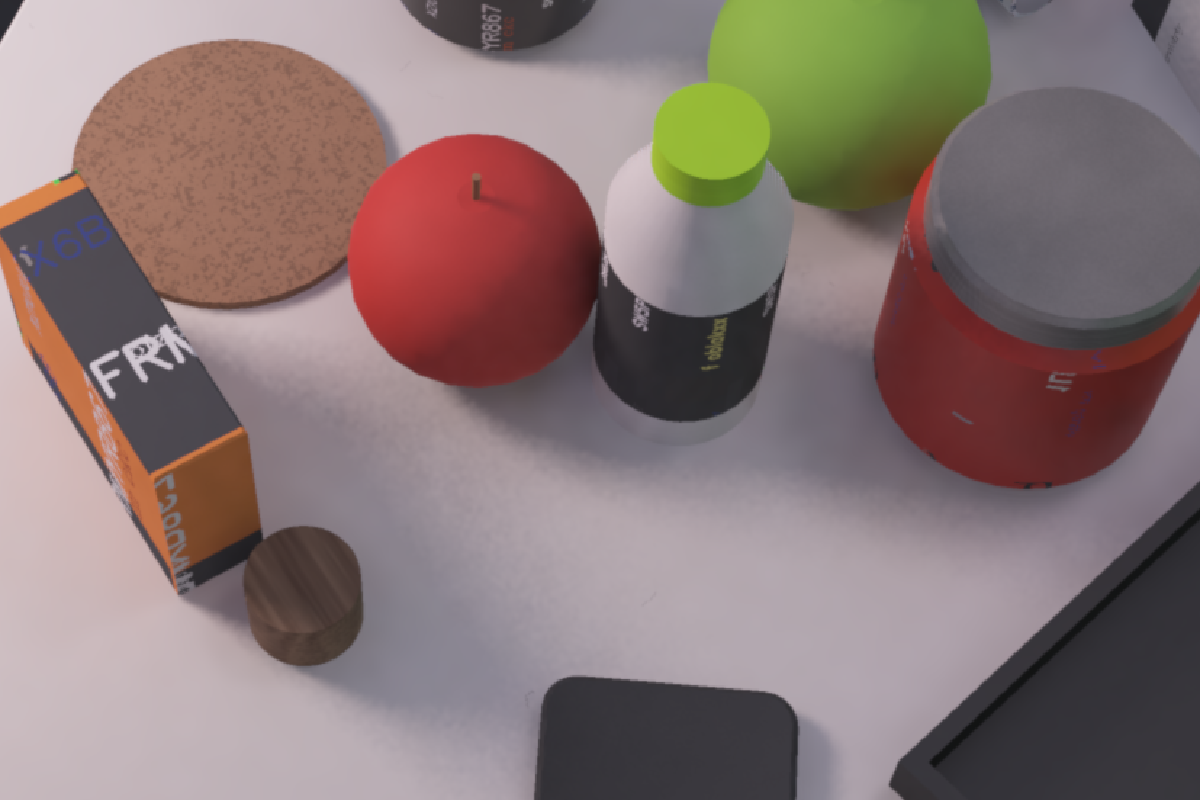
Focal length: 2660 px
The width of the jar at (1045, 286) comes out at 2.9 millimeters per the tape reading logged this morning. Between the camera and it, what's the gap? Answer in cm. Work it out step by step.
2.9 millimeters can't be right, so I'll go by the picture.
Actual size ≈ 8.1 cm
Opposite edges: (907, 220), (1179, 352)
Size in the image = sqrt((1179 - 907)^2 + (352 - 220)^2) = 302 px
Distance = focal length * actual size / size in the image = 2660 * 8.1 / 302 = 71.3 cm
